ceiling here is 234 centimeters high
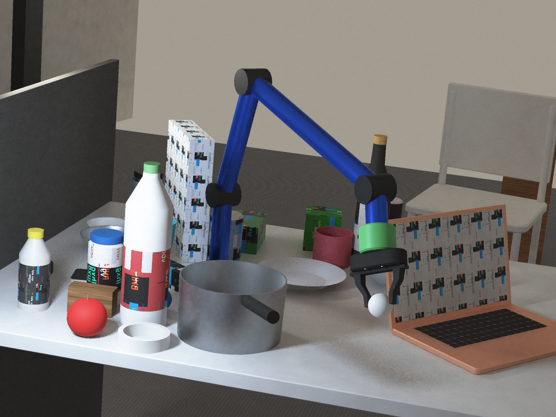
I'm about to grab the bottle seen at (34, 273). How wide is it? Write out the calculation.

Distance ≈ 232.3 cm
Edge pixels: (18, 269), (50, 270)
Size in pixels = √((50 - 18)² + (270 - 269)²) = 32 px
Focal length ≈ 1230 px
Real size = distance × size in pixels / focal length = 232.3 × 32 / 1230 = 6.0 cm
